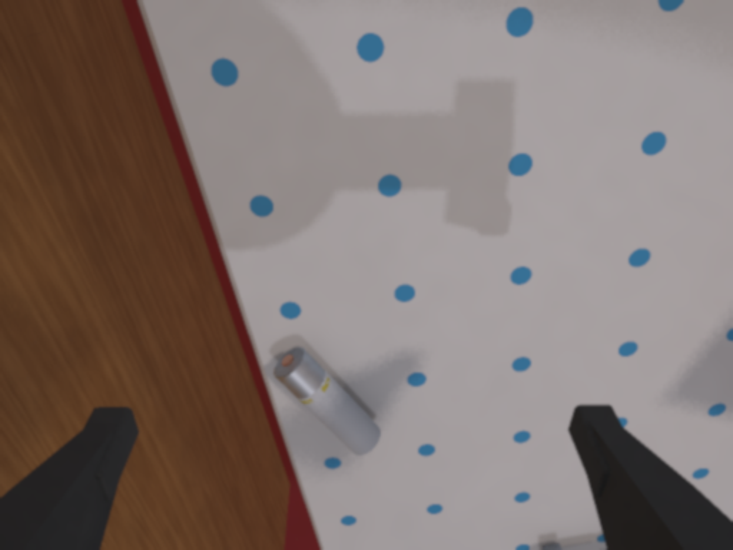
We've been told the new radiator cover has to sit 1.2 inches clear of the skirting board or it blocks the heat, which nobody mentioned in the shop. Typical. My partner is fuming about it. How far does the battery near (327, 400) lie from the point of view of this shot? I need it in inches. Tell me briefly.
The camera is separated from the battery near (327, 400) by 7.9 inches.
